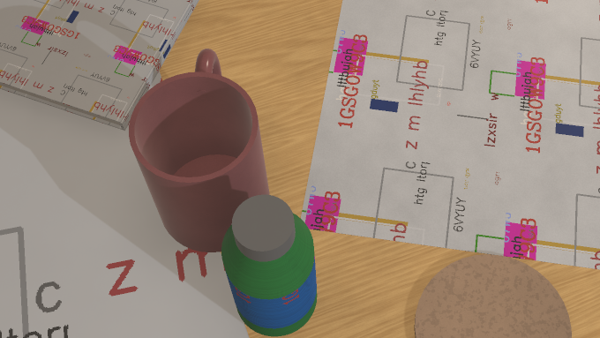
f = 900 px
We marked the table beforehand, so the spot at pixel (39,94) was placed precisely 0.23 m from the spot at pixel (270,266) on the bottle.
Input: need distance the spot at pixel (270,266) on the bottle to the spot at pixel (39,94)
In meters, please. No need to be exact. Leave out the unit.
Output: 0.23
